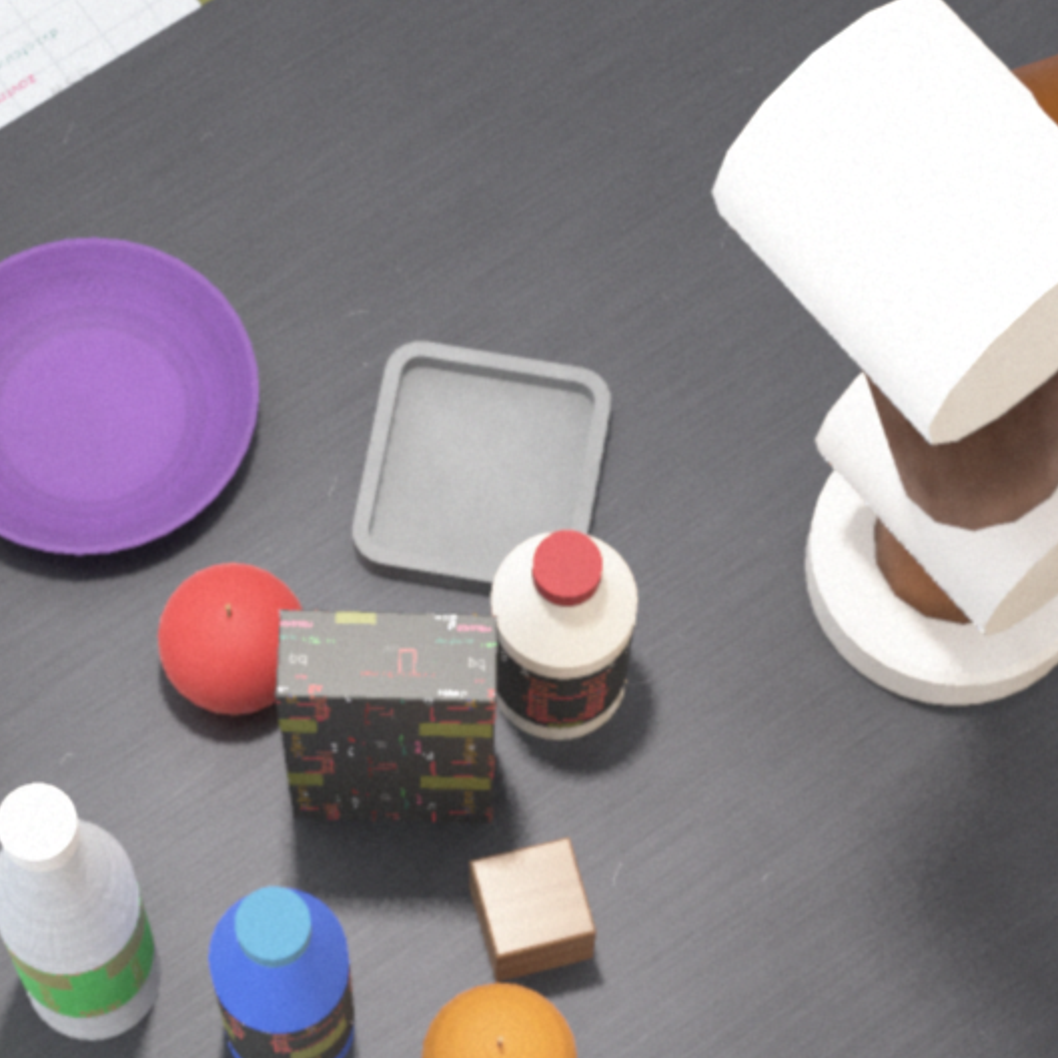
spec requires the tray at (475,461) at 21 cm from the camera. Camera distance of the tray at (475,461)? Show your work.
Real size ≈ 10.7 cm
Endpoints: (369, 452), (594, 491)
Size in pixels = √((594 - 369)² + (491 - 452)²) = 228 px
Focal length ≈ 3520 px
Depth = focal length · real size / size in pixels = 3520 · 10.7 / 228 = 165.2 cm
